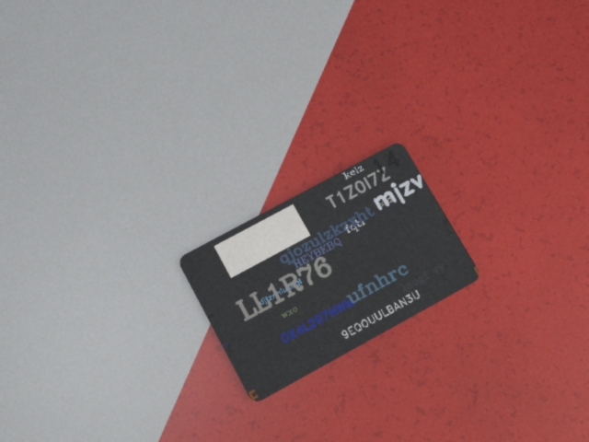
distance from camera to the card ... 11.8 inches.
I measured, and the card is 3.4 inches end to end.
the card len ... 3.4 inches.
